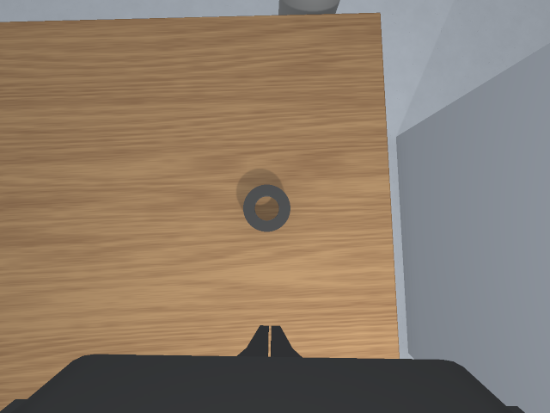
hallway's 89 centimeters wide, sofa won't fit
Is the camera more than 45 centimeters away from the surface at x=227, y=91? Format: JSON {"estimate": false}
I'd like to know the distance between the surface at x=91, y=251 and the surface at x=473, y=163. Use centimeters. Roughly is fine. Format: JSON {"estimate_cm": 81}
